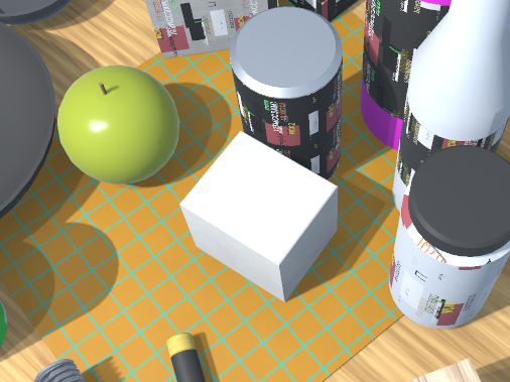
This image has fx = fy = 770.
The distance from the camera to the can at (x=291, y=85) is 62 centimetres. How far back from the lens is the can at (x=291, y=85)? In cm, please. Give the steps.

Depth ≈ 62.0 cm (your figure)
There's nothing to calculate: the depth is 62.0 cm.
